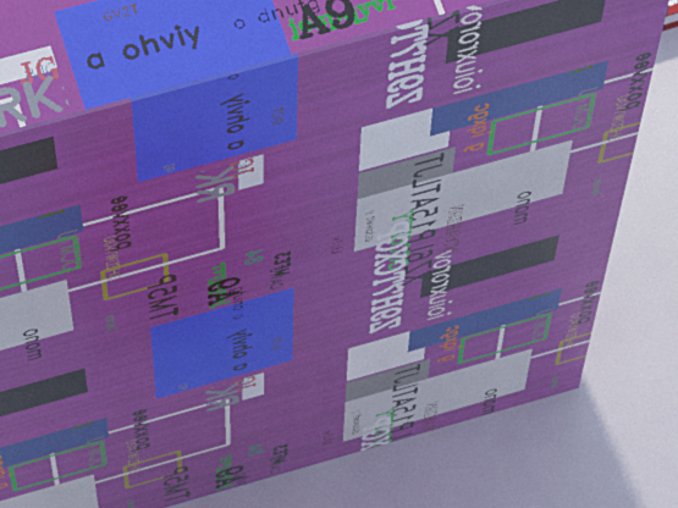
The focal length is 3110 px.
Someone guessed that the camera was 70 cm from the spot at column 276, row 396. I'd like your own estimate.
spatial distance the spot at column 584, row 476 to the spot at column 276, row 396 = 13 cm.
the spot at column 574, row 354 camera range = 103 cm.
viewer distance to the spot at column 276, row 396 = 99 cm.
